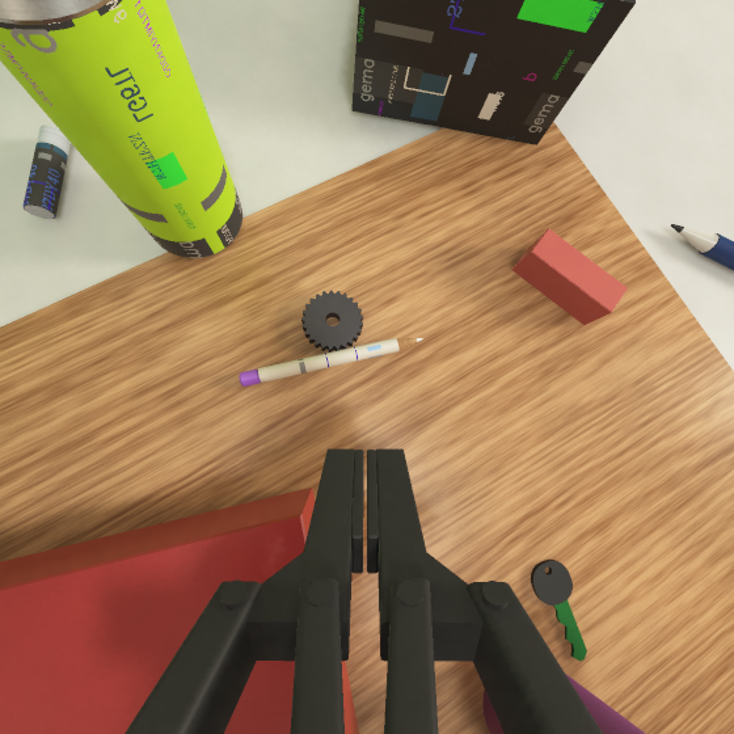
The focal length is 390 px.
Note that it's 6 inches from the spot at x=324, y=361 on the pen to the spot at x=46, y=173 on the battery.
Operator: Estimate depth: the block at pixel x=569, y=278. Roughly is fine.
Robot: That's 7 inches.
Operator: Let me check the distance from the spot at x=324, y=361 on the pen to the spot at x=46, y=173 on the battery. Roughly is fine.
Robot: That's given as 6 inches.
